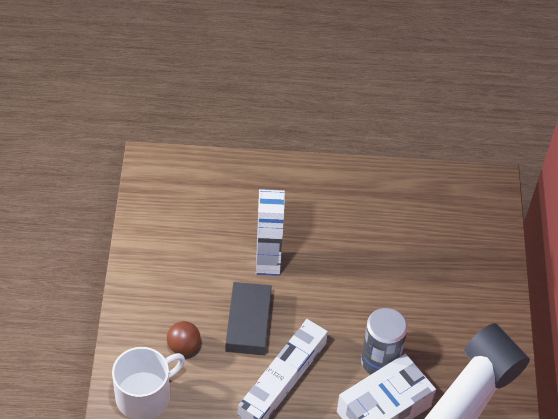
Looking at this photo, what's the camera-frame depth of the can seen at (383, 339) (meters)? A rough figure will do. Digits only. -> 2.1
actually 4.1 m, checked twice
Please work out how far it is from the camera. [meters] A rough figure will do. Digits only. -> 4.1
